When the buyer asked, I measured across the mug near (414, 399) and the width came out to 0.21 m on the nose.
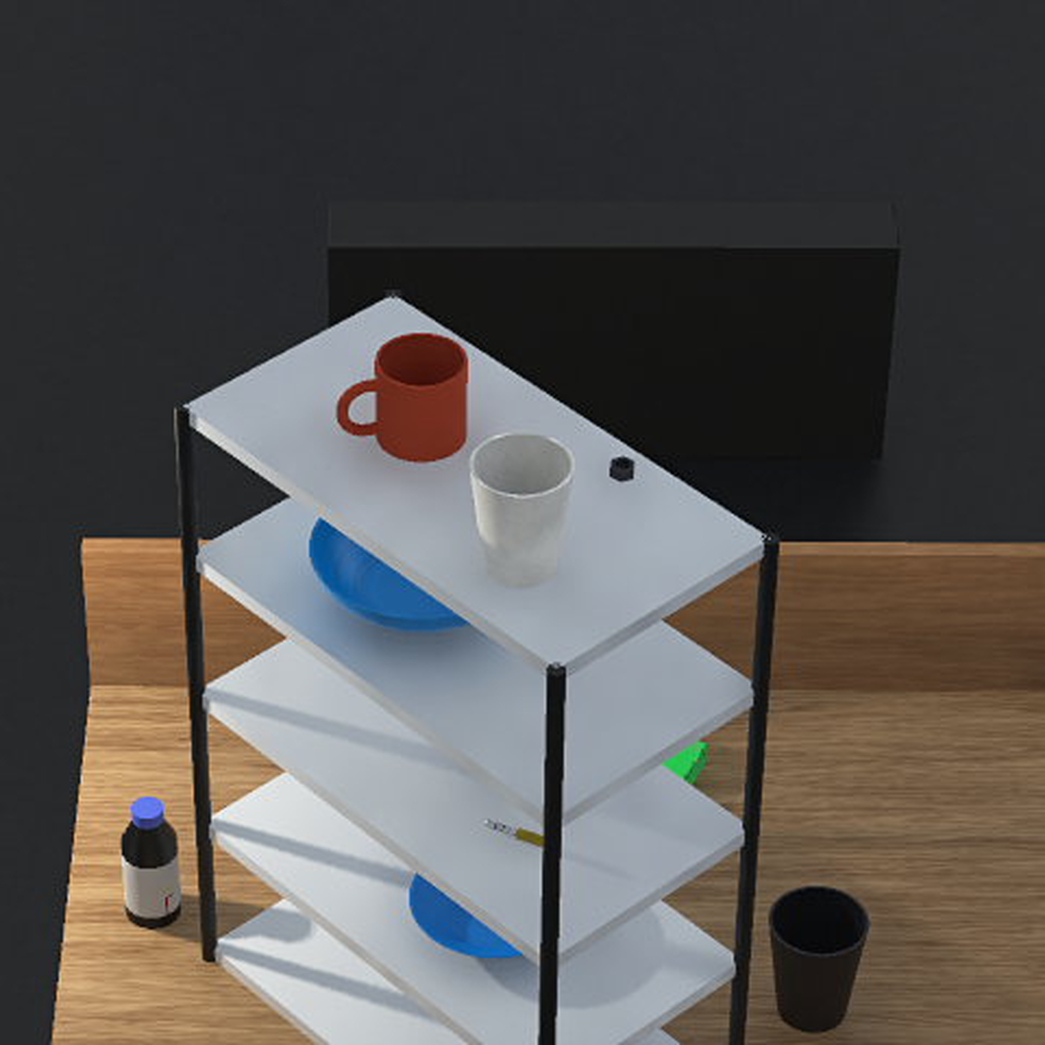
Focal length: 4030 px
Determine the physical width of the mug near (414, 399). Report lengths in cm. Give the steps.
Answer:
True size ≈ 21.0 cm (given)
No estimate is needed, so the answer is 21.0 cm.
